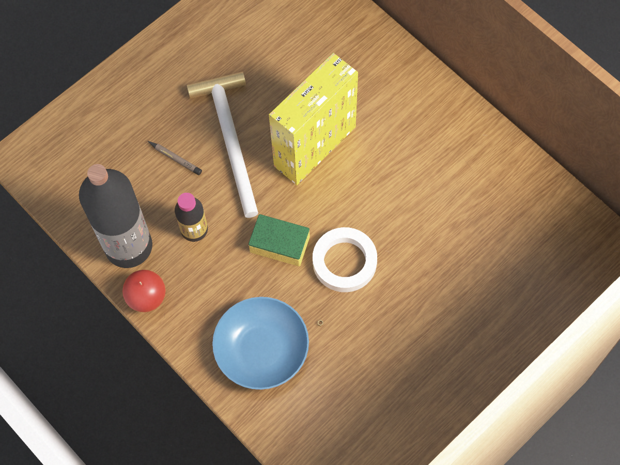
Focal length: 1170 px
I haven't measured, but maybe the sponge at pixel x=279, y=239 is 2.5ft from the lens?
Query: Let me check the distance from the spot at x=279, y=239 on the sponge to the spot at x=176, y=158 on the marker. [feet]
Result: Around 0.9ft, point to point.
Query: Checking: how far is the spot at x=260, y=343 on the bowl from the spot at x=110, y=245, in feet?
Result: About 1ft apart.
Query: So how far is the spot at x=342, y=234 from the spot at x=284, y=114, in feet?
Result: approx 0.8ft
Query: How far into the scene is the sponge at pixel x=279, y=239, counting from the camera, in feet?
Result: 6.8ft or so.
